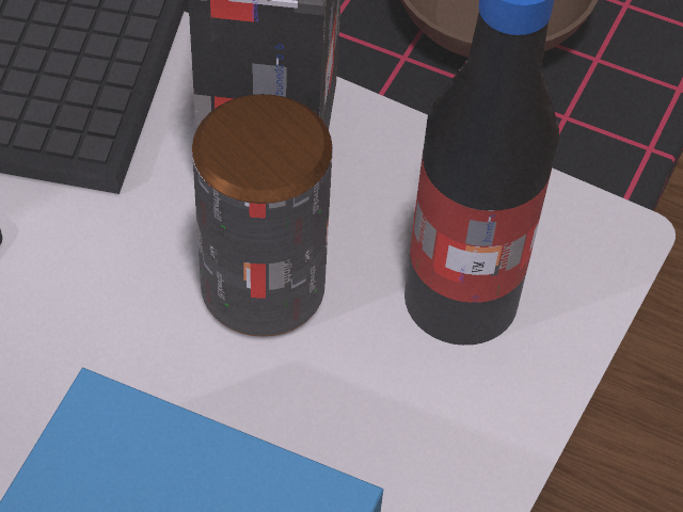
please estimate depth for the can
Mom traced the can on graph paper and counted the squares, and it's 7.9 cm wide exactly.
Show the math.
Actual size ≈ 7.9 cm (as stated)
Edges: (196, 215), (328, 215)
Size in pixels = 328 - 196 = 132 px
Focal length ≈ 1520 px
Distance from the camera = focal length × actual size / size in pixels = 1520 × 7.9 / 132 = 91.0 cm
